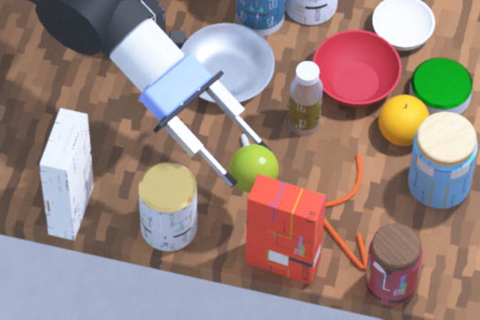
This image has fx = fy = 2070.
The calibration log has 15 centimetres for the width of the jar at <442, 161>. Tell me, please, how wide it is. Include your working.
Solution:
True span ≈ 15.0 cm (your figure)
Answer: 15.0 cm
